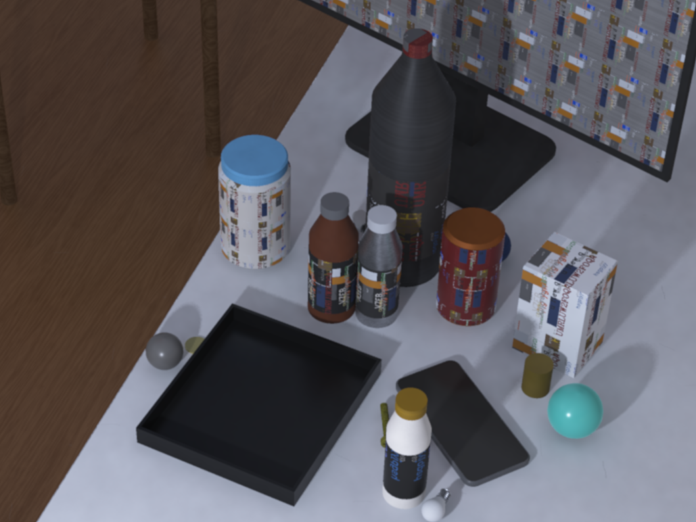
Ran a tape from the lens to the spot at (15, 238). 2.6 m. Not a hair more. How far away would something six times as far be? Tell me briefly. It works out to 15.6 m.
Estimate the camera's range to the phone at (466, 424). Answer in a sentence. The z-distance from the camera to the phone at (466, 424) is 1.54 m.
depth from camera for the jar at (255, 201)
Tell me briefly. The jar at (255, 201) sits 1.62 m from the camera.
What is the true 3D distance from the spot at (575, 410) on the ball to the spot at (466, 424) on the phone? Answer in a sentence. Measured in 3D, the distance from the spot at (575, 410) on the ball to the spot at (466, 424) on the phone is 0.1 m.
